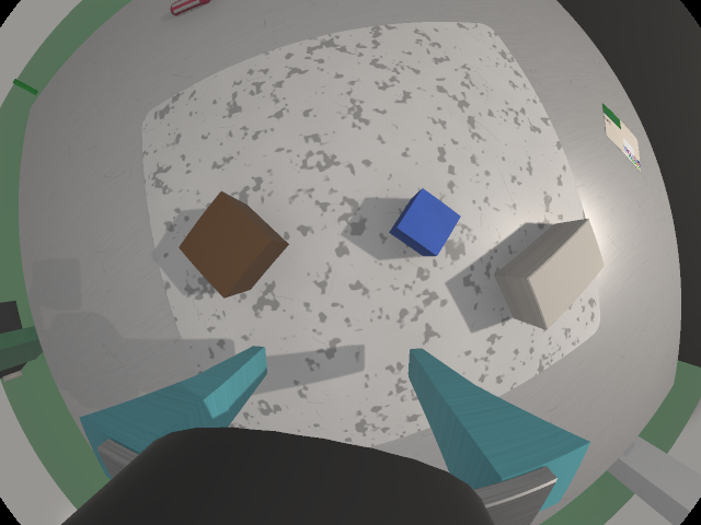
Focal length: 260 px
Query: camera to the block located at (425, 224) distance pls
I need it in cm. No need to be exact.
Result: 14 centimeters
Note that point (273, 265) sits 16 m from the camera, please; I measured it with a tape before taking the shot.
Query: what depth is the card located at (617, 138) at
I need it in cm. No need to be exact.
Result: 17 centimeters
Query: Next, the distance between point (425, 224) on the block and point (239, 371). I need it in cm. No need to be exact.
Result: 12 centimeters
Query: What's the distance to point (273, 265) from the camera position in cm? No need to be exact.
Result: About 16 centimeters, going by the photo. Is 16 m a typo?
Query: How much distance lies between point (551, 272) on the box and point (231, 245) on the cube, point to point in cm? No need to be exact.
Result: 18 centimeters
